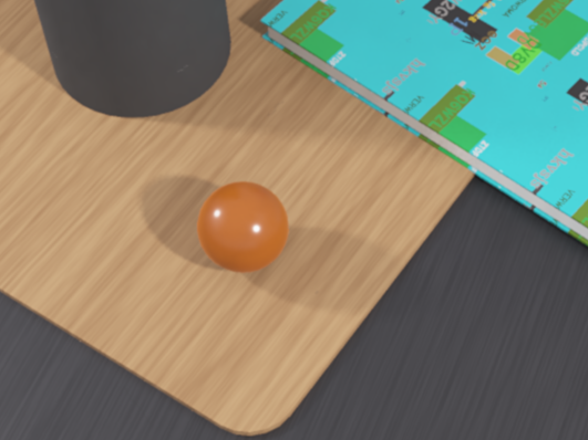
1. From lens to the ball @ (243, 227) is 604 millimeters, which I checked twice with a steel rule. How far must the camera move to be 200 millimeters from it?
404 millimeters
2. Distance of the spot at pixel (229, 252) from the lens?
about 608 millimeters
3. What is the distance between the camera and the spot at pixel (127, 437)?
about 595 millimeters
